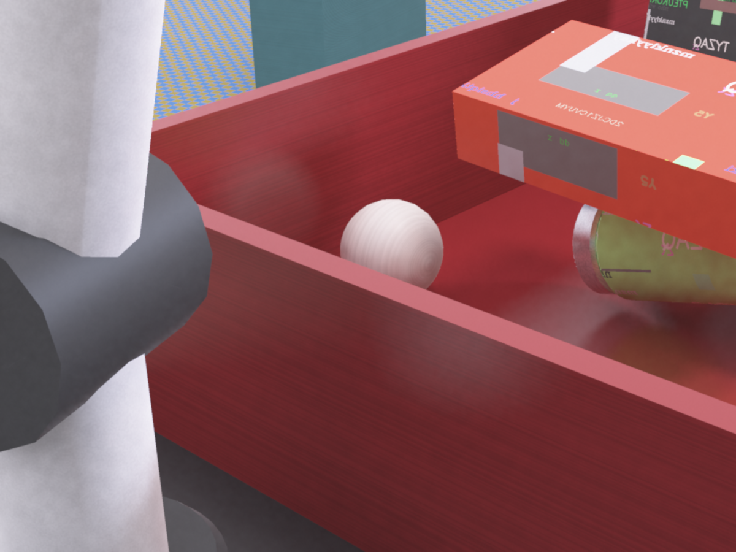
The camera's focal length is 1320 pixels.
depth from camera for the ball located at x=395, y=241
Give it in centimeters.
70 cm.

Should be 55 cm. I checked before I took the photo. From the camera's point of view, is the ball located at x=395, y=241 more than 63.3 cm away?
Nope.

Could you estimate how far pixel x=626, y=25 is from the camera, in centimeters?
72.7 cm.

